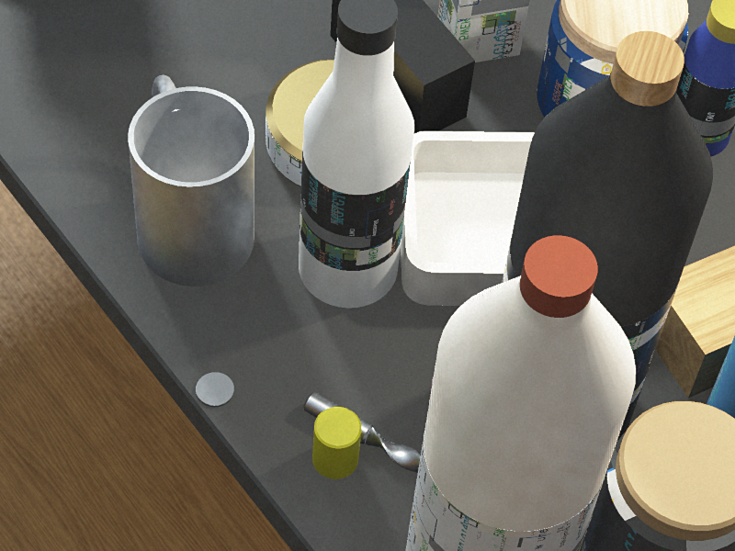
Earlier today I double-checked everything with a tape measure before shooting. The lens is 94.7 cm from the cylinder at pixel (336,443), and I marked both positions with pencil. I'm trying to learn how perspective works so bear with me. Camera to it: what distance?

You said it's 94.7 cm.

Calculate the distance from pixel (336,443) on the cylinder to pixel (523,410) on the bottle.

It comes to 22.5 cm.

